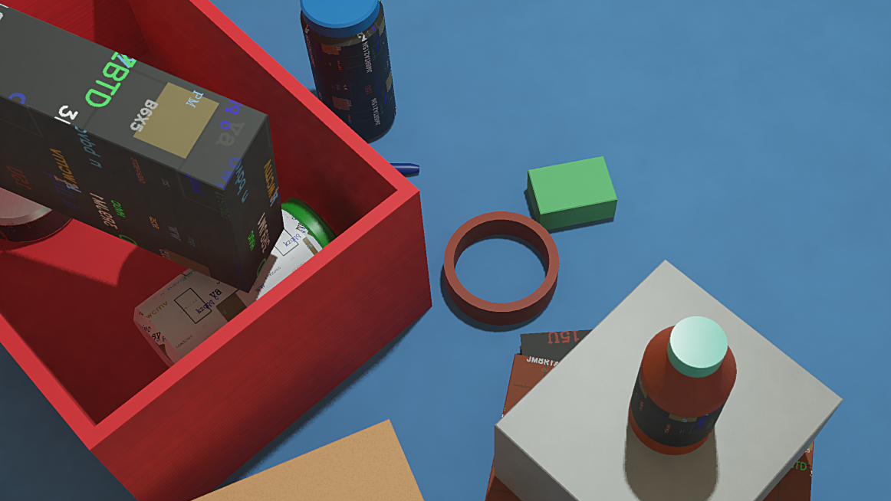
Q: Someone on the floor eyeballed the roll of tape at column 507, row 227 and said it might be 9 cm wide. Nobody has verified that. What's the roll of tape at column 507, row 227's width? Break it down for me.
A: Depth: about 86.8 cm
Endpoints: (444, 268), (558, 268)
Span in the image = 558 - 444 = 114 px
Focal length: about 1100 px
Actual span = depth * span in the image / focal length = 86.8 * 114 / 1100 = 9.0 cm
